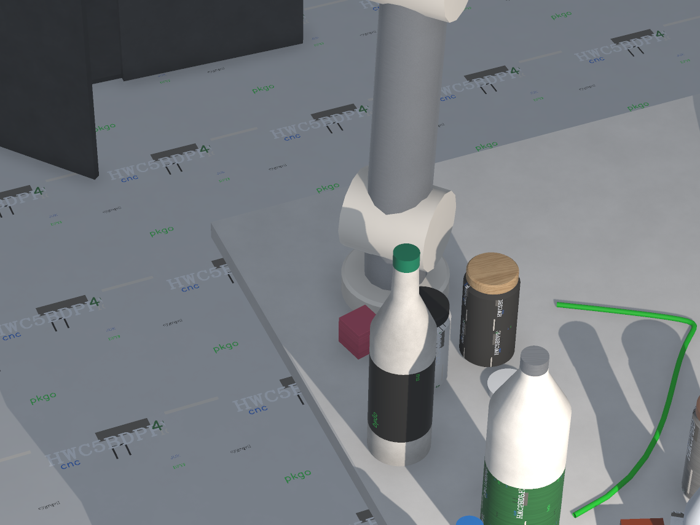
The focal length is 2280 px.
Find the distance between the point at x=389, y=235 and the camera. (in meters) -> 2.78 m.
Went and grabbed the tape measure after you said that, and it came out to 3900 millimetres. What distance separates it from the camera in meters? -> 3.9 m.
